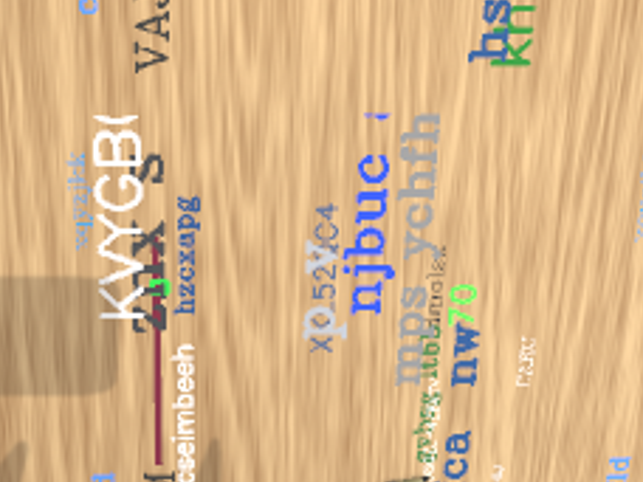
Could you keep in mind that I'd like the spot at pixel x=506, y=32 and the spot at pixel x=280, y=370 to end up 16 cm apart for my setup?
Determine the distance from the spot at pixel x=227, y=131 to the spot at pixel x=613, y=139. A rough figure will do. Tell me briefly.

~13 cm

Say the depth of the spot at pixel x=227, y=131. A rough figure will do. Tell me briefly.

Approximately 21 cm.

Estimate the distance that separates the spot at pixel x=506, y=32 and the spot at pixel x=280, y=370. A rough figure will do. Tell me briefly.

About 13 cm, straight-line.

